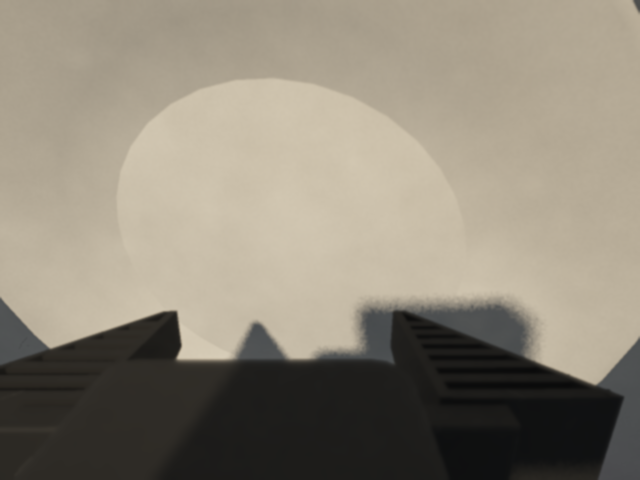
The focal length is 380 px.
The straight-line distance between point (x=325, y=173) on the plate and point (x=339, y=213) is 0.016 metres.
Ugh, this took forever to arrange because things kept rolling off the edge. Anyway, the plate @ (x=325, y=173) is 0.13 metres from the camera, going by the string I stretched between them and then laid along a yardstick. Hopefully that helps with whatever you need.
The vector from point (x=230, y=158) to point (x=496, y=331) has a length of 0.122 metres.
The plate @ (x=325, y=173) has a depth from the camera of 0.13 metres.
